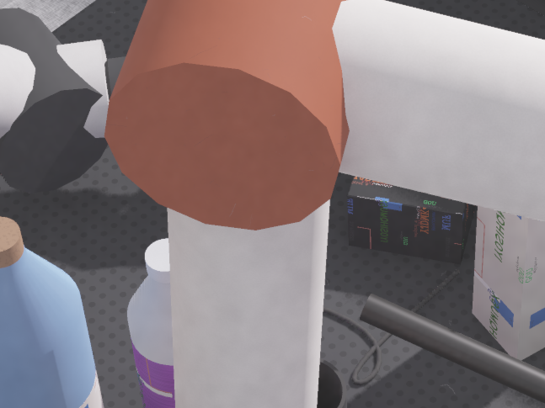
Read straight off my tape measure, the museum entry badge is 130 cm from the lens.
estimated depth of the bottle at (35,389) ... 125.7 cm
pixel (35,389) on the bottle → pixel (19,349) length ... 4.1 cm
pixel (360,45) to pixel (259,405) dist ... 26.6 cm
